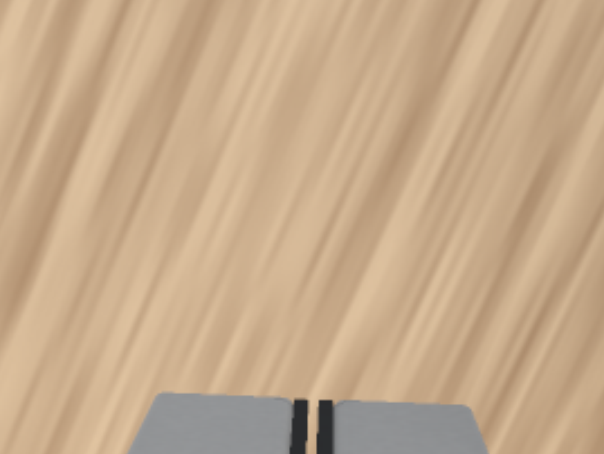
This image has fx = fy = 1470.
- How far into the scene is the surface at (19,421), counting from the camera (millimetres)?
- 181 mm
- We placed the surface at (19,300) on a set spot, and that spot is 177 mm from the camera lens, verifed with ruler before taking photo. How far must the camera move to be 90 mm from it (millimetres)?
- 87 mm
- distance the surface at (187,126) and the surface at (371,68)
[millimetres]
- 22 mm
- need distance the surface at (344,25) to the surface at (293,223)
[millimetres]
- 24 mm
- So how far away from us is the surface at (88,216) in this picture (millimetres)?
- 174 mm
